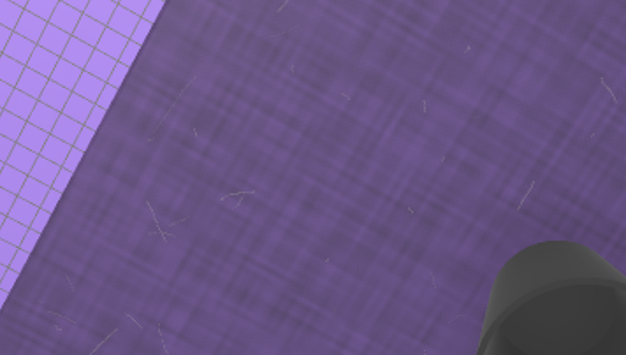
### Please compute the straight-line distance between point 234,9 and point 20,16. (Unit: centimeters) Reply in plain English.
Point 234,9 and point 20,16 are 69.4 centimeters apart.

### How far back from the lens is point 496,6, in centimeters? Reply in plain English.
Point 496,6 sits 49.4 centimeters from the camera.

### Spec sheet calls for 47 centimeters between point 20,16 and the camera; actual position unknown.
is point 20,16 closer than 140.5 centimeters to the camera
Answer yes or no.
Yes

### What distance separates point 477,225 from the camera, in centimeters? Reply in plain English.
Relative to the camera, point 477,225 sits at a depth of 52.3 centimeters.

